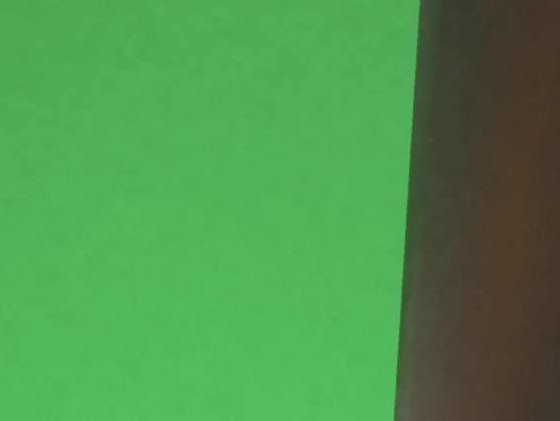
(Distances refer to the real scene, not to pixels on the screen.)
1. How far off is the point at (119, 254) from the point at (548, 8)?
Around 1756 mm
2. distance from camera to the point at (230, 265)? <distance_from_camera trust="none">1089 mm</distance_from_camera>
Around 1901 mm
